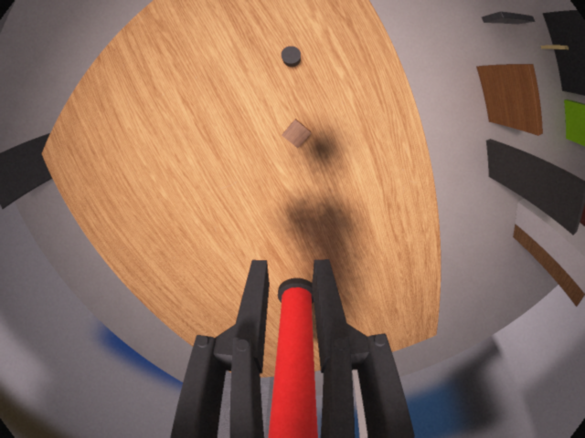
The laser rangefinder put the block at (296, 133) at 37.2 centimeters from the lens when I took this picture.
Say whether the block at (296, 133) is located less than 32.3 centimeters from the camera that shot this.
No.
